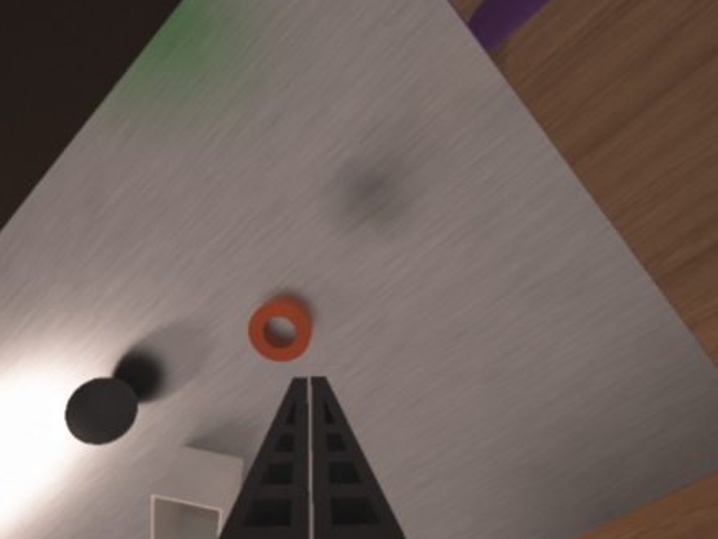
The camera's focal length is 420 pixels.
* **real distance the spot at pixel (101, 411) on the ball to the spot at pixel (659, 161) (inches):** 48
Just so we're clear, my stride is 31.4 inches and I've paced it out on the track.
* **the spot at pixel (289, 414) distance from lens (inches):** 3.7
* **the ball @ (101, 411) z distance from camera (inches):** 14.1
